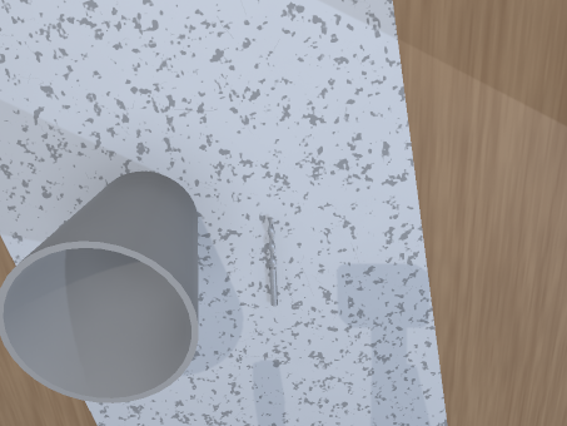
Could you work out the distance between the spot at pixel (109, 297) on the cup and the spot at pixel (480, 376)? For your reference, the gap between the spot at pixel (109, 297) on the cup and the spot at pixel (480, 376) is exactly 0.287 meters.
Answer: 0.287 meters.
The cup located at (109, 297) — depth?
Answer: 0.342 meters.
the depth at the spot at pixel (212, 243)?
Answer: 0.382 meters.
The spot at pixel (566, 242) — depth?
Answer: 0.39 meters.
